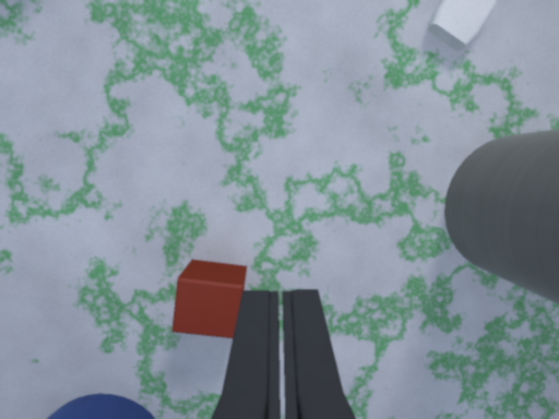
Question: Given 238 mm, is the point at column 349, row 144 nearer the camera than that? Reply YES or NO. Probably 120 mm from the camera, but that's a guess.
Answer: YES

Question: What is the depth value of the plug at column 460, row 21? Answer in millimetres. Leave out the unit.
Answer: 138

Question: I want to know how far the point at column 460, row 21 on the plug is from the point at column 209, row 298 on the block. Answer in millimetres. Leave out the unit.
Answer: 154

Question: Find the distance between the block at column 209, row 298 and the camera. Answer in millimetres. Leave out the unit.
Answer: 128

